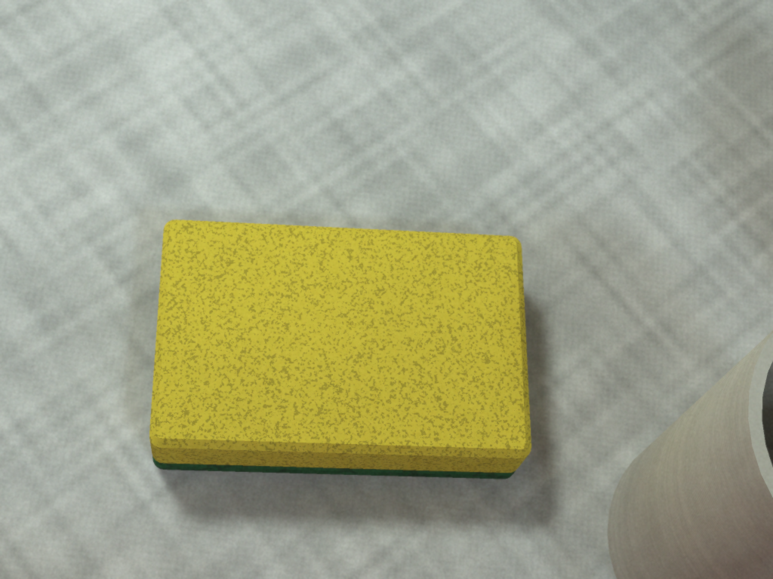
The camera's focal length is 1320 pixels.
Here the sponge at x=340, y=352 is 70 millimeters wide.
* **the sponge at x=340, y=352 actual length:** 102 millimeters
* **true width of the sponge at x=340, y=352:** 70 millimeters
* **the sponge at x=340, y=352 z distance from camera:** 364 millimeters
